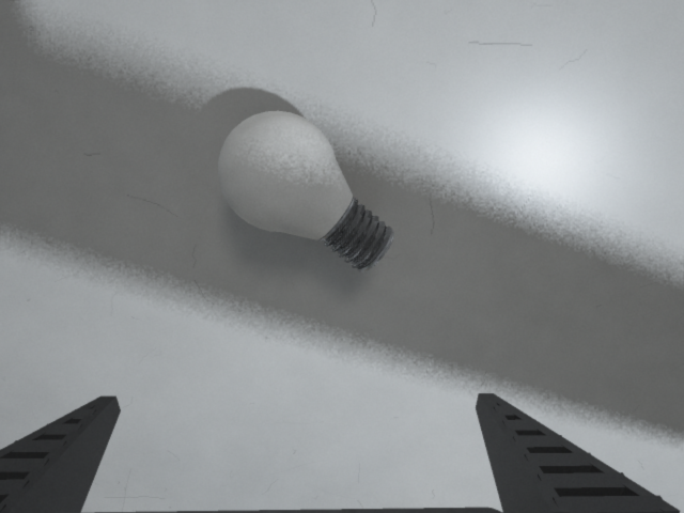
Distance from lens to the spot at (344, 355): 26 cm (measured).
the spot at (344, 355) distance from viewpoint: 26 cm.
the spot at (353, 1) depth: 17.8 cm.
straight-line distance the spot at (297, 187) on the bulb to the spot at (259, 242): 7.2 cm.
